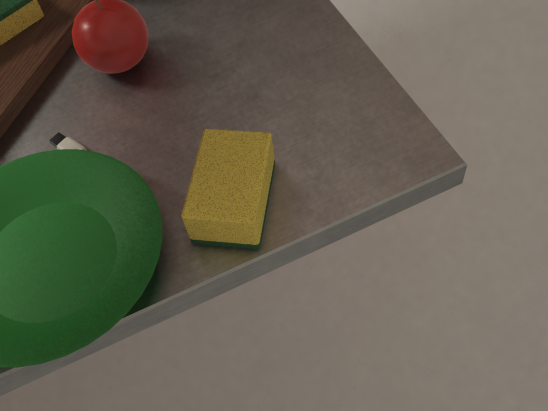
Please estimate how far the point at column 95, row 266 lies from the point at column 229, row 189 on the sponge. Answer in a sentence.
I get 12.3 centimeters.
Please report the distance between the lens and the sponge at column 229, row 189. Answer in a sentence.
I'd say 49 centimeters.
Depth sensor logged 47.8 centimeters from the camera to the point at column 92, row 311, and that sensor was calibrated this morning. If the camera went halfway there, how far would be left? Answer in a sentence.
That would be 23.9 centimeters.
